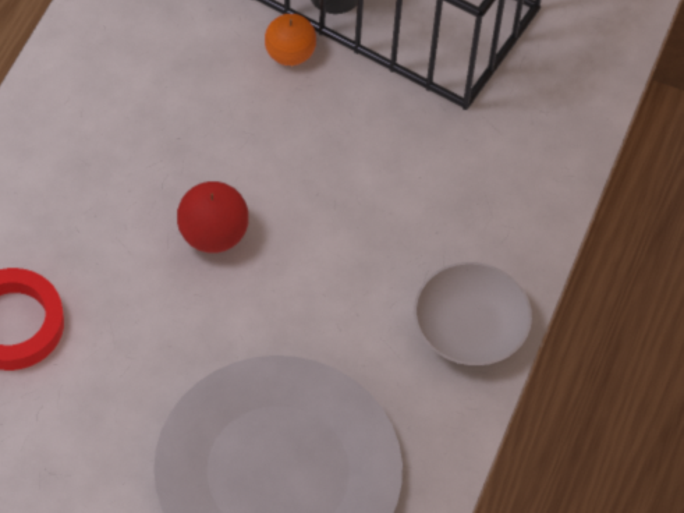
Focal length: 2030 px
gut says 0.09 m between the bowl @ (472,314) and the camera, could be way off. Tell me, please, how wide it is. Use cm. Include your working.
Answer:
Depth ≈ 215.5 cm
Edge pixels: (414, 313), (531, 313)
Apparent size = 531 - 414 = 117 px
Real size = depth * apparent size / focal length = 215.5 * 117 / 2030 = 12.4 cm
